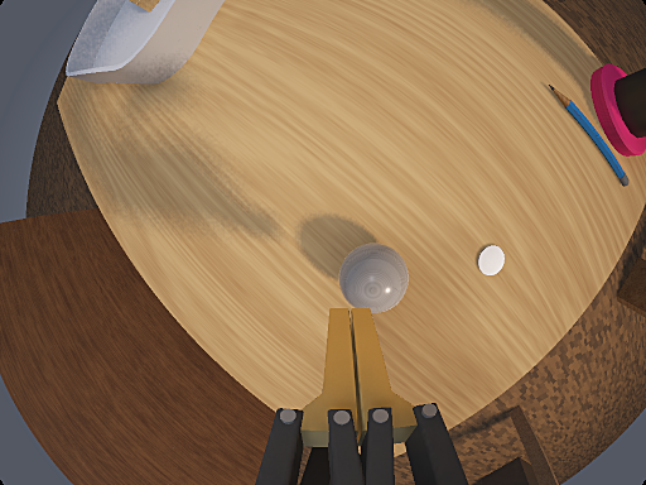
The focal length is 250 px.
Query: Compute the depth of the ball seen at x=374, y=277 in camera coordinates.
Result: 128 mm.
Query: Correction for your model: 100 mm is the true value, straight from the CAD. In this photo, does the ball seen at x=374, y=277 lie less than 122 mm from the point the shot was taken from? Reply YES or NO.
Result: YES.
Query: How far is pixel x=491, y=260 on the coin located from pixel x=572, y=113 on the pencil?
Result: 114 mm.
